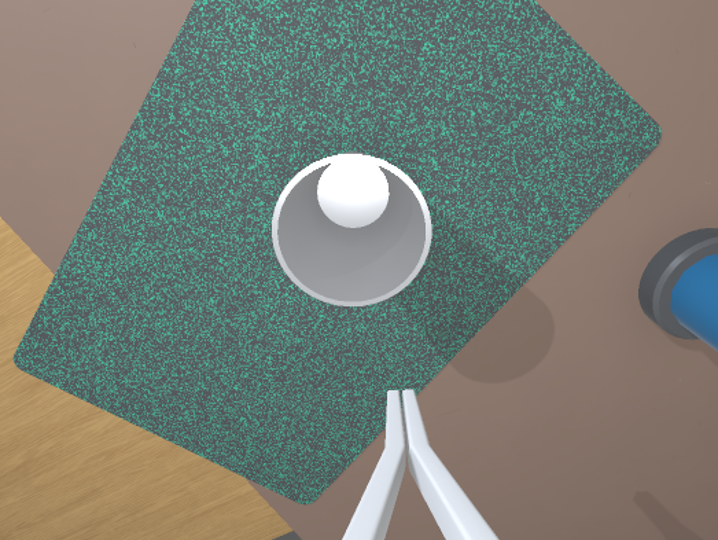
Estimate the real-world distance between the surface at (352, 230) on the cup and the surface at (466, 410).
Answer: 20.6 centimeters
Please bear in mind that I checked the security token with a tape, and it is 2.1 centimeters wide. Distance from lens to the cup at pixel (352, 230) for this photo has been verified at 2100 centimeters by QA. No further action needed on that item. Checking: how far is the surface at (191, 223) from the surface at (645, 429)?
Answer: 45 centimeters
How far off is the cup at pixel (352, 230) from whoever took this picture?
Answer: It looks closer to 31.3 centimeters, so I'd double-check that 2100 centimeters.
